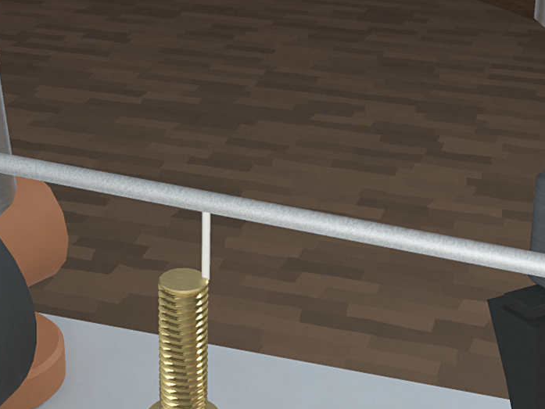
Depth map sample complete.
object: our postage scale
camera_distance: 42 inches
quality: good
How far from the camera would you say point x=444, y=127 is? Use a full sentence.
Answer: Point x=444, y=127 has a depth from the camera of 123.4 inches.
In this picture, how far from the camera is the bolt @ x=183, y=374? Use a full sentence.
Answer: The z-distance from the camera to the bolt @ x=183, y=374 is 14.5 inches.
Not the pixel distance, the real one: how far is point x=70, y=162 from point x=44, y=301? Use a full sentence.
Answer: Taking depth into account, point x=70, y=162 and point x=44, y=301 are 26.4 inches apart.
